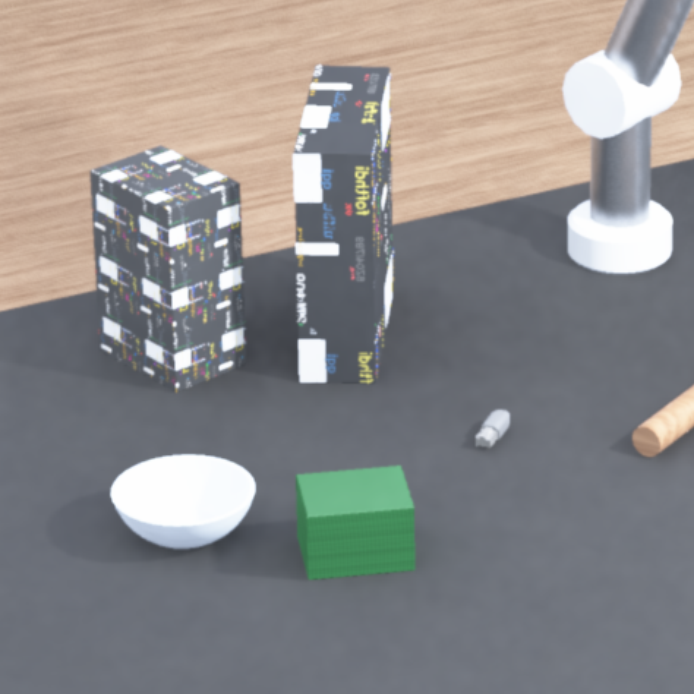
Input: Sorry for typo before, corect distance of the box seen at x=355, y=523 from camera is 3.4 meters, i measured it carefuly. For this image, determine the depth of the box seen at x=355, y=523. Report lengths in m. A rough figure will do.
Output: 3.4 meters.
